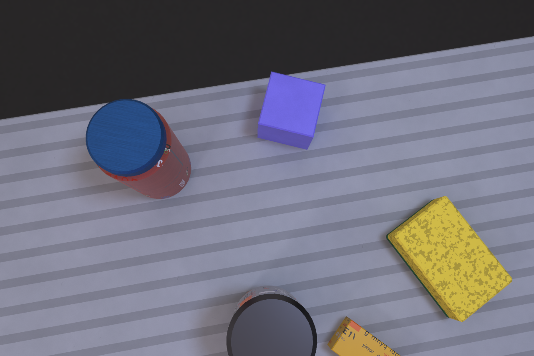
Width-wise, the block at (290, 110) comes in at 5.6cm.
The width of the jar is 6.4cm.
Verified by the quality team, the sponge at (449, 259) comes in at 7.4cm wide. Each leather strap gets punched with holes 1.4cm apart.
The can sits 37.5cm from the camera.
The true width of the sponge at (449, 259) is 7.4cm.
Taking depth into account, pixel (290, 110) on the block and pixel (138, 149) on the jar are 16.6cm apart.
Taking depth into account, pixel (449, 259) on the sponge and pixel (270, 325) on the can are 20.3cm apart.
